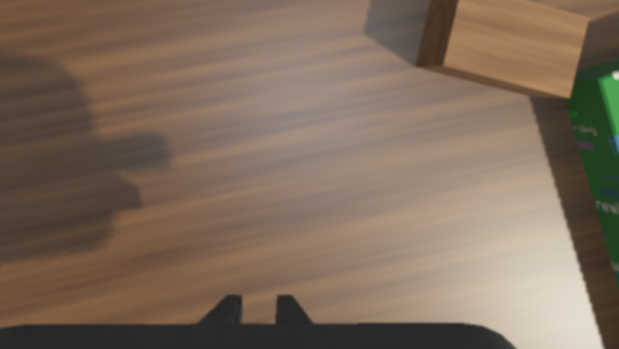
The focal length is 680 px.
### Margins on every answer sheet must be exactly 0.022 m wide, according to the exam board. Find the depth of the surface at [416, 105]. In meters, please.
0.225 m.

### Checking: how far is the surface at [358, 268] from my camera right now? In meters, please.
0.229 m.

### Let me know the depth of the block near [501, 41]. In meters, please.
0.203 m.

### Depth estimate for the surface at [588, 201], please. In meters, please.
0.243 m.

